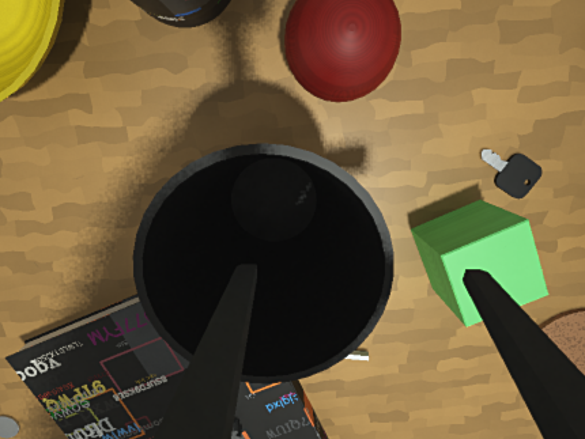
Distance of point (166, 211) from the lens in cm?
11.8 centimetres
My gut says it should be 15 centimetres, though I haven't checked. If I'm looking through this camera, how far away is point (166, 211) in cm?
11.8 centimetres
